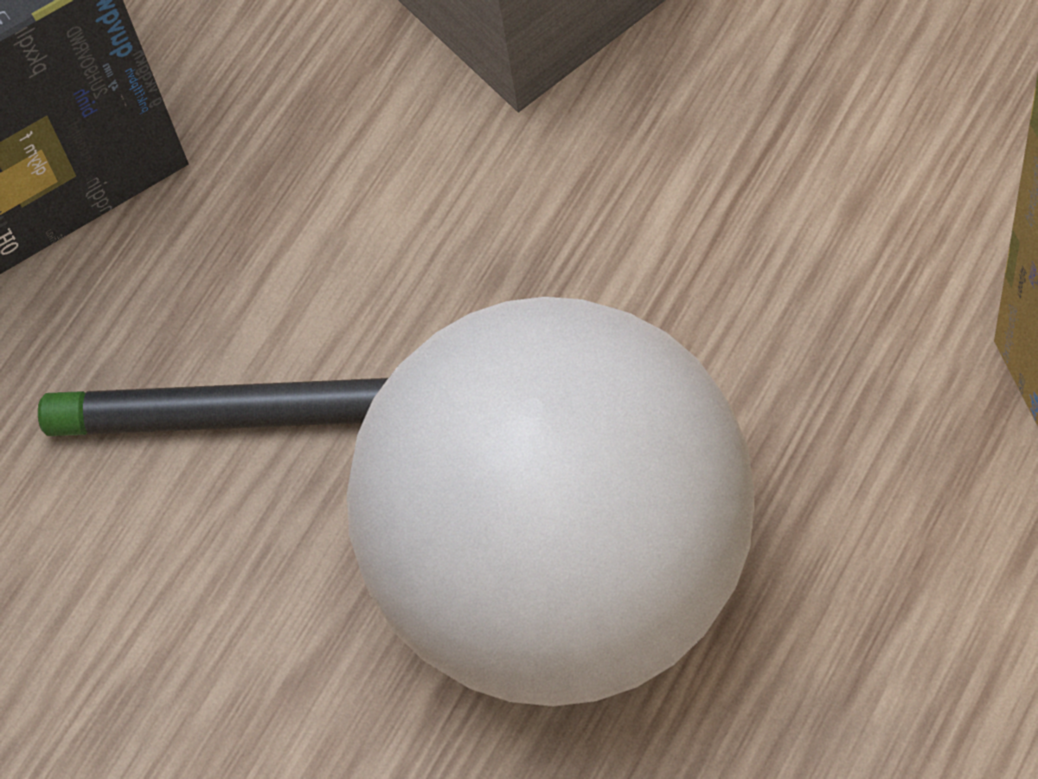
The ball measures 0.07m across.
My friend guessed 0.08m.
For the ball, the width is 0.07m.
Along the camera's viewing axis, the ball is 0.387m out.
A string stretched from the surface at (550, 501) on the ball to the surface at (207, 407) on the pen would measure 0.107m.
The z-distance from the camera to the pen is 0.47m.
